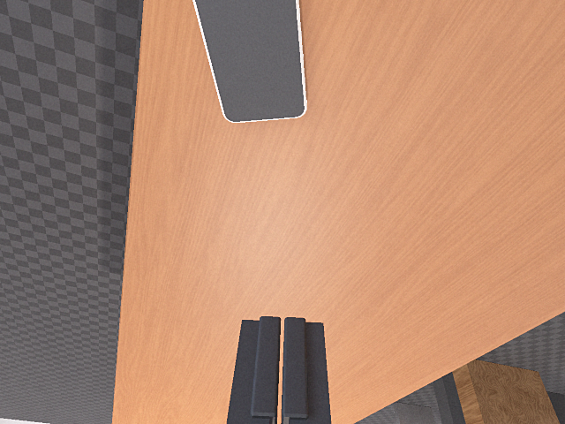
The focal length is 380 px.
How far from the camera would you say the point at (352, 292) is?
Roughly 55.4 centimetres.

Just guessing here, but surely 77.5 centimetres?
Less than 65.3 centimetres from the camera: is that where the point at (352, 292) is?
Yes.

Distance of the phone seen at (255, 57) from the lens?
Roughly 29.3 centimetres.

